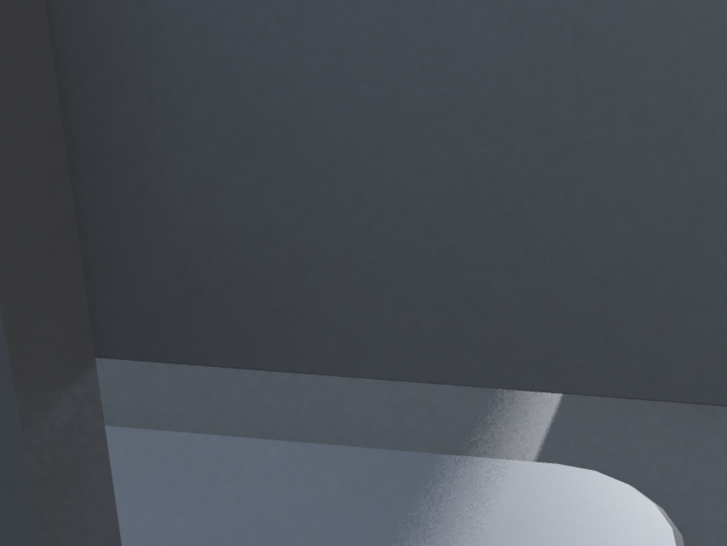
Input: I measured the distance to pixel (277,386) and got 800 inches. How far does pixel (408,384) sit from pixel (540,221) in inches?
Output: 7 inches
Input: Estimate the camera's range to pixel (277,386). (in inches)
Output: That 800 inches doesn't fit this picture. I'd estimate 14 inches.
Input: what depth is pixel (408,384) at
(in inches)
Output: 14 inches
